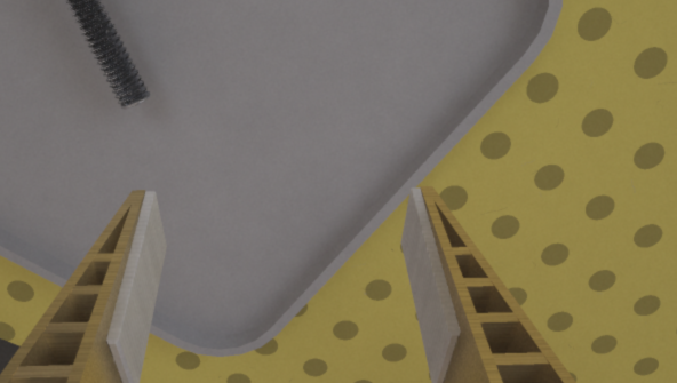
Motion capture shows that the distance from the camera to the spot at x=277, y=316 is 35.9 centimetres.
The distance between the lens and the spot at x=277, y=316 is 35.9 centimetres.
